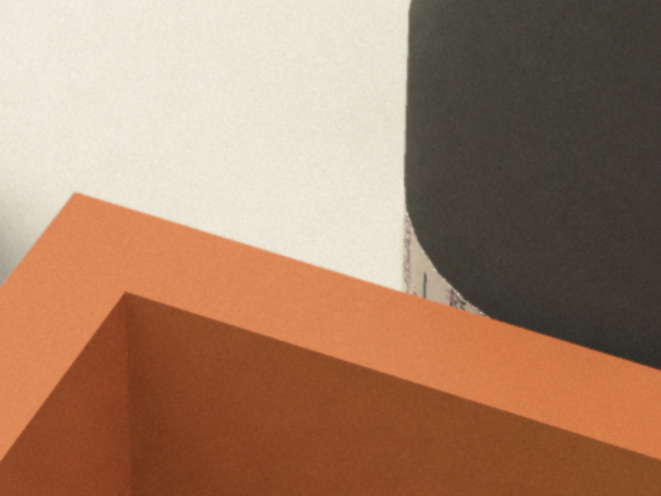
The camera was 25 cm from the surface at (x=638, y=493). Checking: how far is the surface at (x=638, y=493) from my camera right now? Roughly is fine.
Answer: 25 cm
